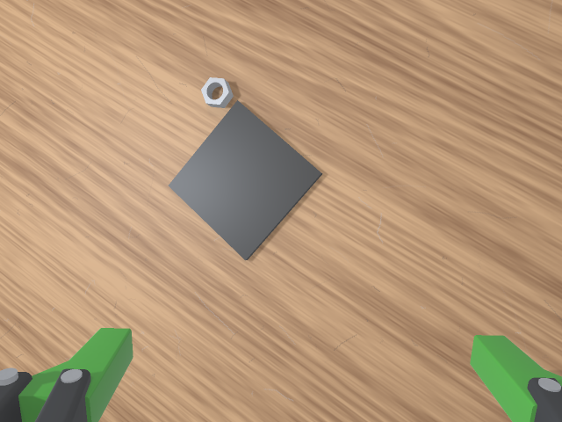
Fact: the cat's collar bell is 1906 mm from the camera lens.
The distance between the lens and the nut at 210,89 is 327 mm.
